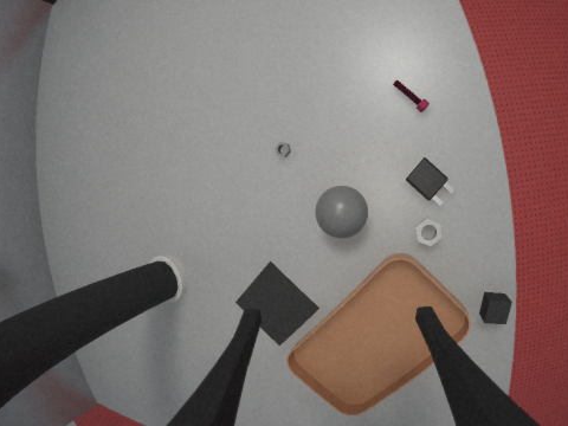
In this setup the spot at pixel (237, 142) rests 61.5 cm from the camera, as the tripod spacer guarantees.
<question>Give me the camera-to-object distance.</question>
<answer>Based on your figure, 61.5 cm.</answer>
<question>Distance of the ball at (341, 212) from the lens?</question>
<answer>Depth: 45.6 cm.</answer>
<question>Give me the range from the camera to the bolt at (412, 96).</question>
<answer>46 cm.</answer>
